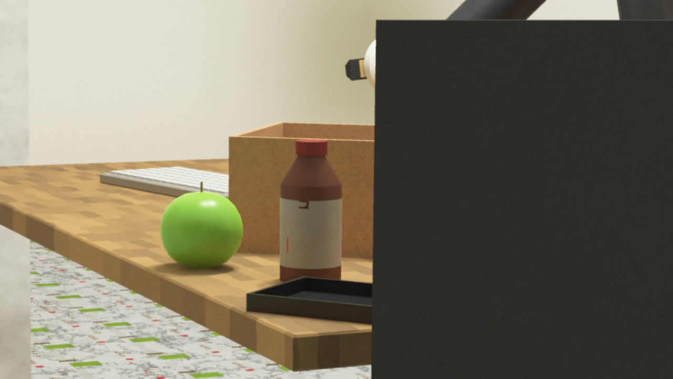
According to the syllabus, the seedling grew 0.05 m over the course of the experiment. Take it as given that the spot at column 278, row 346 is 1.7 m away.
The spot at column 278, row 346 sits 1.7 m from the camera.
